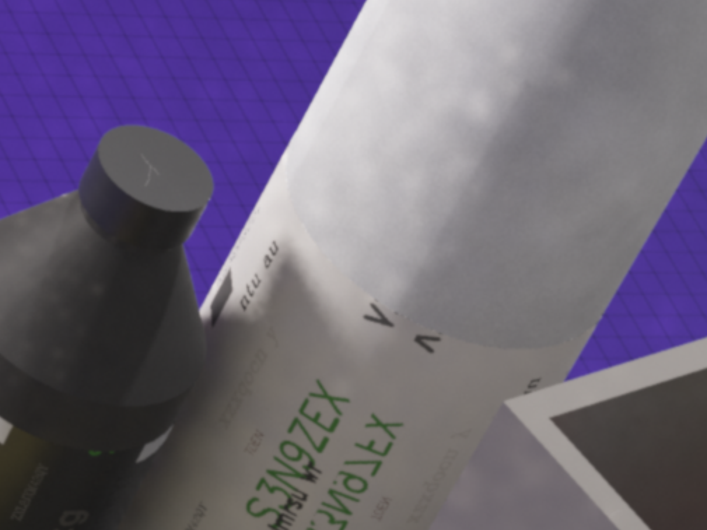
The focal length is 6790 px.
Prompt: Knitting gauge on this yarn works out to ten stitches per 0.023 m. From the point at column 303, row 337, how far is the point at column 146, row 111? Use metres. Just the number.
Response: 1.3

